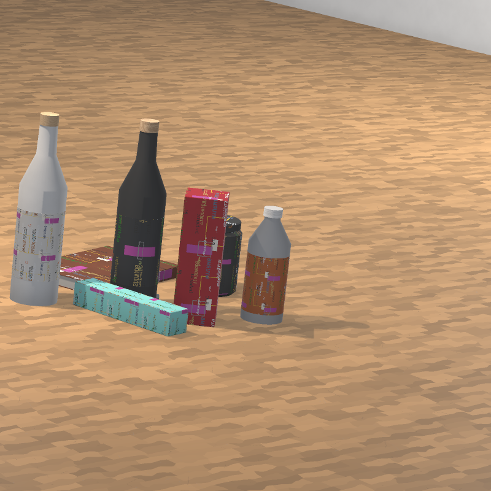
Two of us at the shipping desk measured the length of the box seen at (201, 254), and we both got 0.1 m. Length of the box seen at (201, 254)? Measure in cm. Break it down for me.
Physical span = 10.0 cm (from the question)
Answer: 10.0 cm
